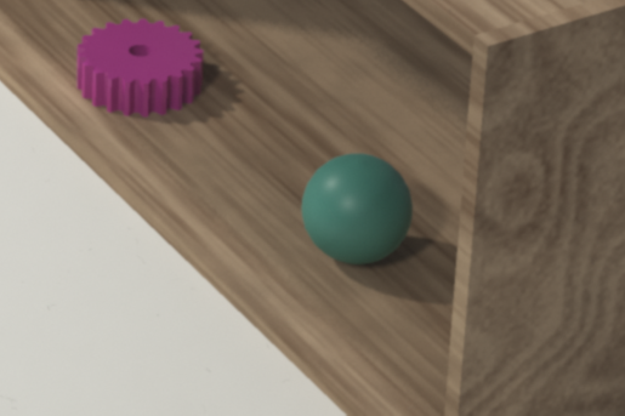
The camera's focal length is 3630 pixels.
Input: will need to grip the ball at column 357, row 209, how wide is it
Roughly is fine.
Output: About 4 cm.
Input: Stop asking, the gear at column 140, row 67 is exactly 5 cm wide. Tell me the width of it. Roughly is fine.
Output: 5 cm, as you mentioned.
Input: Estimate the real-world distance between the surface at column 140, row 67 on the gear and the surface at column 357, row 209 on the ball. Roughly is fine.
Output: It comes to 15 cm.
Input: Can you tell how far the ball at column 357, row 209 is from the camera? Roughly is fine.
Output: It's 133 cm away.
